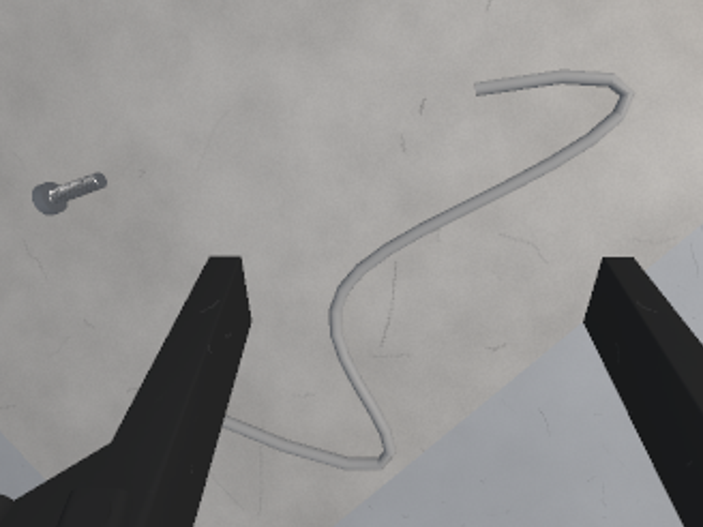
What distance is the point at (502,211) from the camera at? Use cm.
~16.3 cm
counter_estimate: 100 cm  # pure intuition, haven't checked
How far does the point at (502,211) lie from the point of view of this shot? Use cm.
~16.3 cm
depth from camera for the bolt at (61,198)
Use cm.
~18.2 cm
